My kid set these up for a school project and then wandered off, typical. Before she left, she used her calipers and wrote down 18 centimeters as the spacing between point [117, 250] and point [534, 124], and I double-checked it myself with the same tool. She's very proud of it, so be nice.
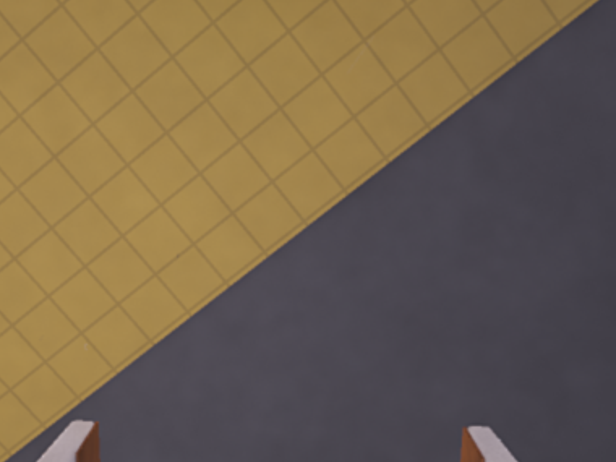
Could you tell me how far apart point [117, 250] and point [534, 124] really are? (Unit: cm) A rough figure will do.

18 centimeters

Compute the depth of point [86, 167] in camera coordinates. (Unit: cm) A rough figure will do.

23 centimeters

